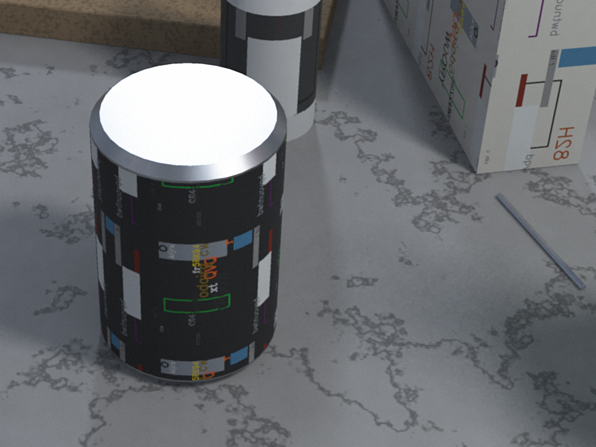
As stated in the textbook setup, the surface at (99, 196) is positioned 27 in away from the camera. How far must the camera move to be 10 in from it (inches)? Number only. 17
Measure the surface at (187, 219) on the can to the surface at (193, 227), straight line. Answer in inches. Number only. 0.2
